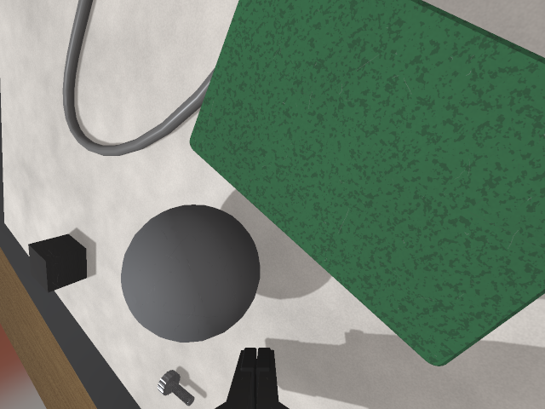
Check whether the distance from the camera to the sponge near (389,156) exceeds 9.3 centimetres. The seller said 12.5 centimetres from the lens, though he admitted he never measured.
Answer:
no
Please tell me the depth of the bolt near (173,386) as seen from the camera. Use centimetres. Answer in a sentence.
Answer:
I'd estimate 20.4 centimetres.
